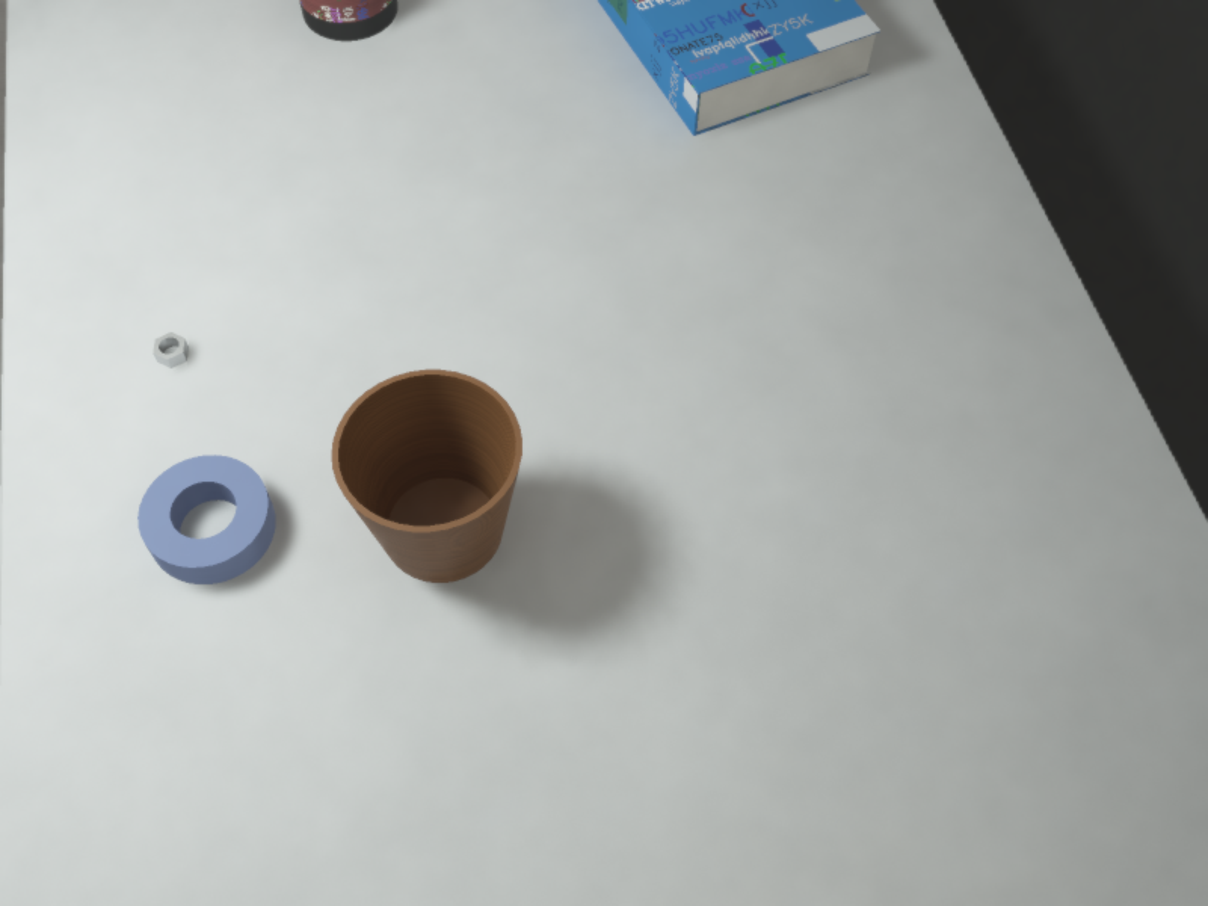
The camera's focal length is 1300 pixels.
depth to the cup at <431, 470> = 66cm
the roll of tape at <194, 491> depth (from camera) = 64.9cm
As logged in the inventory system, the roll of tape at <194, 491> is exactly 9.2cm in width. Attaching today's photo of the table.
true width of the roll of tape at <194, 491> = 9.2cm
